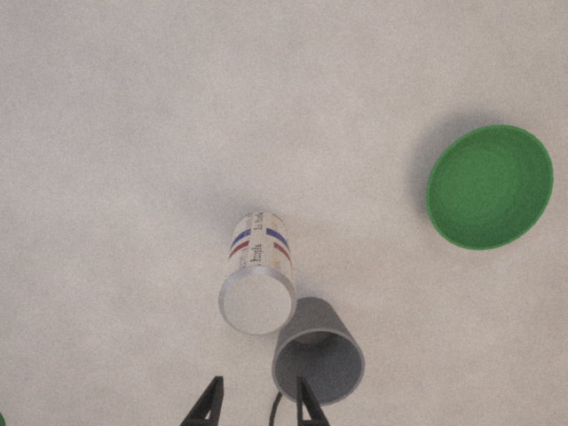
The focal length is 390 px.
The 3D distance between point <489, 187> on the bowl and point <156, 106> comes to 32.4 centimeters.
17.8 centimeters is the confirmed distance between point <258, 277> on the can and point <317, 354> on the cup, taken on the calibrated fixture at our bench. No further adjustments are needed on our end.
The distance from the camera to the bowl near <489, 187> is 34.3 centimeters.
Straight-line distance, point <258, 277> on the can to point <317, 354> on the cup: 17.8 centimeters.
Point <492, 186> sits 34.3 centimeters from the camera.
